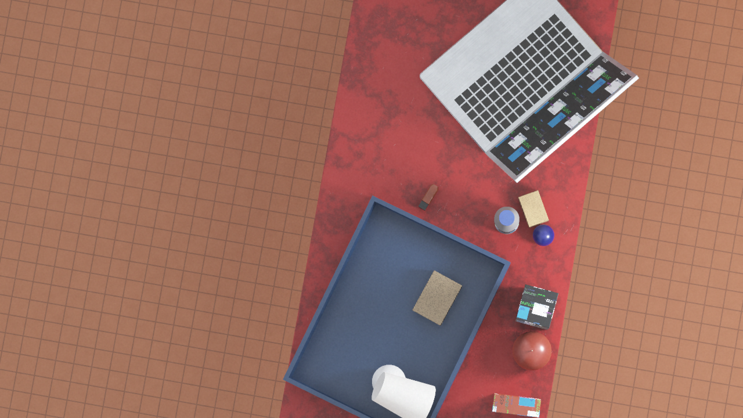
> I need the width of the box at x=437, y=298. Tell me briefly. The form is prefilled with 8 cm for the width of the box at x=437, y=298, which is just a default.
6 cm, roughly.
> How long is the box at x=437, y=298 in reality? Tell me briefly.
9 cm end to end.
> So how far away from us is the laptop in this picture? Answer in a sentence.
It's roughly 487 cm from the lens.
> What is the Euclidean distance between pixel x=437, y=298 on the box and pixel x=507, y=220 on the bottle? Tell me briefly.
Roughly 22 cm in a straight line.
